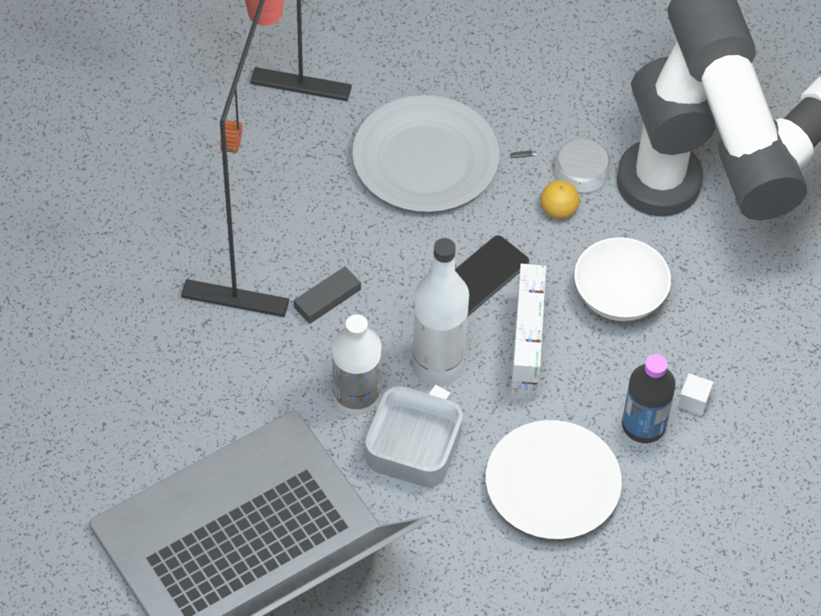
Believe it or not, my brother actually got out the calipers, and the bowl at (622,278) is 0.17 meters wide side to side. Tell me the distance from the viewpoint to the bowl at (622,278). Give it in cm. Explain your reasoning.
Real size = 17.0 cm (as stated)
Edges: (575, 279), (670, 279)
Apparent size = 670 - 575 = 95 px
Focal length ~ 2300 px
Distance from the camera = focal length * real size / apparent size = 2300 * 17.0 / 95 = 411.6 cm
